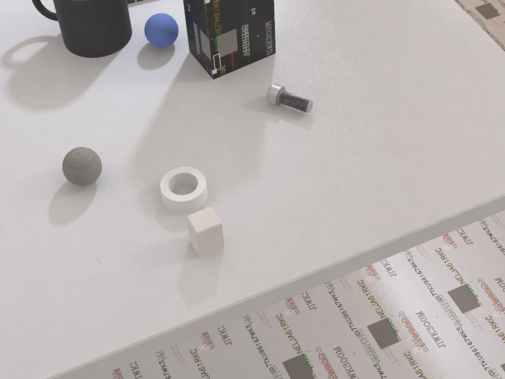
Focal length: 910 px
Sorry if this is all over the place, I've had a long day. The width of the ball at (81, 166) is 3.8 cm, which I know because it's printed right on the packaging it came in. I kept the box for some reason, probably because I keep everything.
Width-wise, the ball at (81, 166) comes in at 3.8 cm.
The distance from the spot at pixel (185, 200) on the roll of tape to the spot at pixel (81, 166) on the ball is 10.9 cm.
